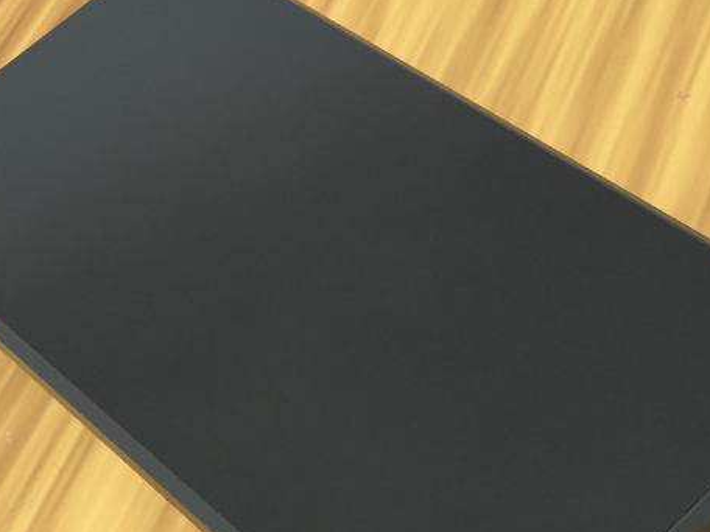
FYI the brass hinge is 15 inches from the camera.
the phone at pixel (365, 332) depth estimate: 9.8 inches.
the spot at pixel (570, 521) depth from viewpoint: 8.7 inches.
